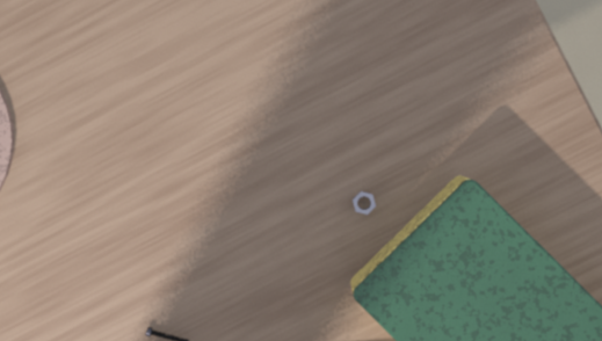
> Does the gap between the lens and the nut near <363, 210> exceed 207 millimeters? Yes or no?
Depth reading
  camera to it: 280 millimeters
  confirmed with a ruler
yes
